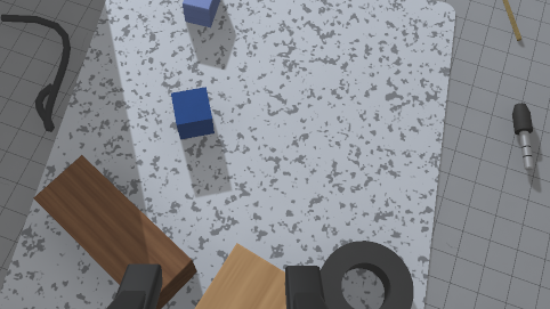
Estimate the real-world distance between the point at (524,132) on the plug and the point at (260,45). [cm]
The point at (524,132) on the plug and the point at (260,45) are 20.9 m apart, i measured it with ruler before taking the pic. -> I think there's been a mix-up: it looks like 20.9 centimeters, not 20.9 m.
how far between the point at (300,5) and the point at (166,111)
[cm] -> approx 14.3 centimeters
